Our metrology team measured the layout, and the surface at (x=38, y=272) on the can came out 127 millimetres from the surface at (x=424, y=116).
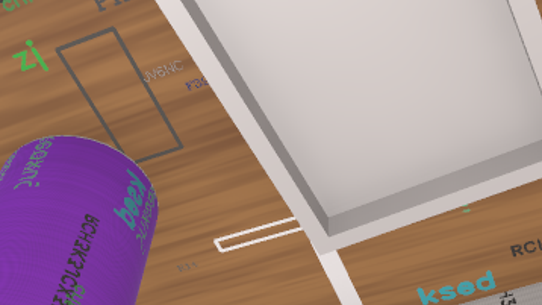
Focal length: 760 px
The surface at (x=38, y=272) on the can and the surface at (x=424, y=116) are 127 millimetres apart.
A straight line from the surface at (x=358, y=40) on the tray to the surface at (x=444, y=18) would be 26 millimetres long.
